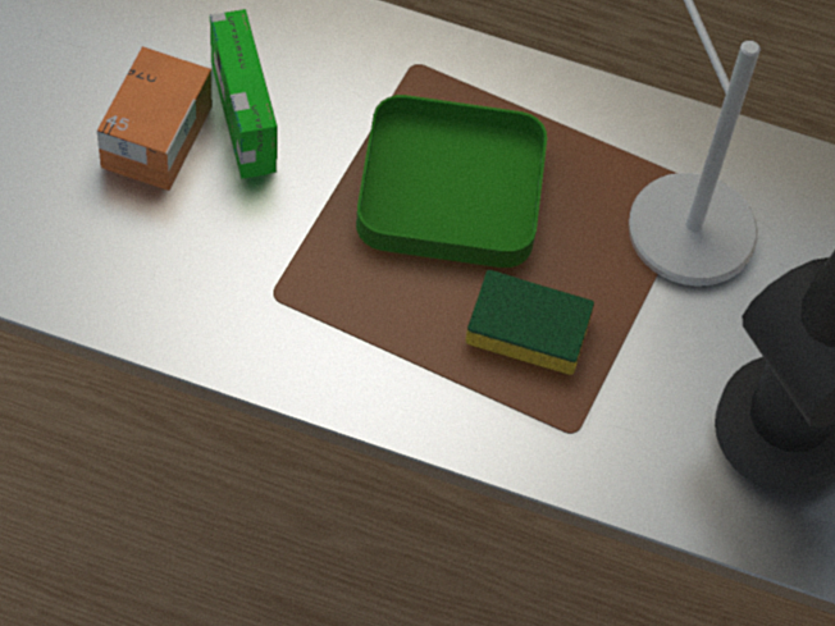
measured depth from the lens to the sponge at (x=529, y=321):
2.18 meters
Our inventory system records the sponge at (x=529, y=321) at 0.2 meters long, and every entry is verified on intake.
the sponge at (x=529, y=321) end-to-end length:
0.2 meters
